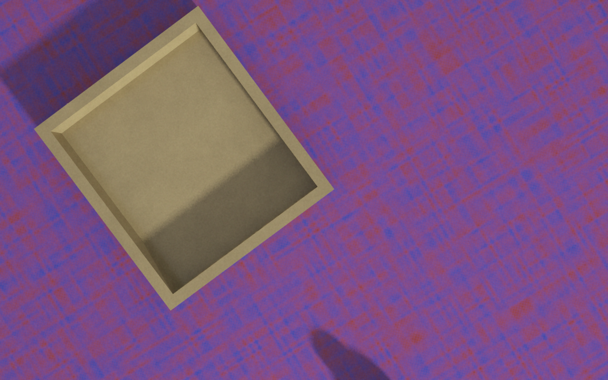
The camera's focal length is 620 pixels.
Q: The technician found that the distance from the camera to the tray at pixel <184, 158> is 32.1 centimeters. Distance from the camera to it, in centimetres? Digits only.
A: 32.1
